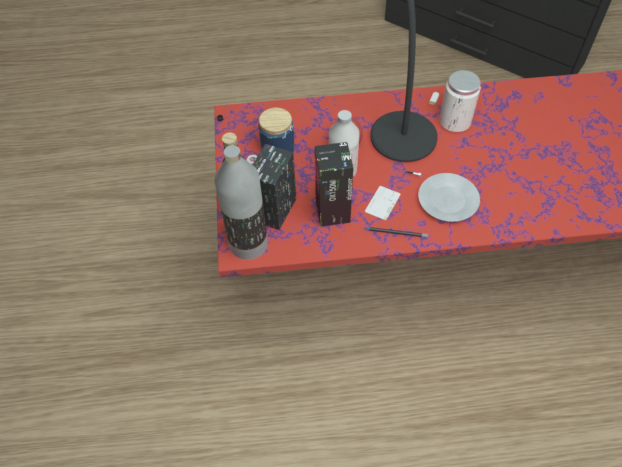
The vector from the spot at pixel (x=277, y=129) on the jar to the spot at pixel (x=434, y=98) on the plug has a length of 0.5 m.
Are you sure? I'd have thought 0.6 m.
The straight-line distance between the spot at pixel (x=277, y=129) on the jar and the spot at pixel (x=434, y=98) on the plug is 0.5 m.
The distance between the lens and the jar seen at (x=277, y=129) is 1.5 m.
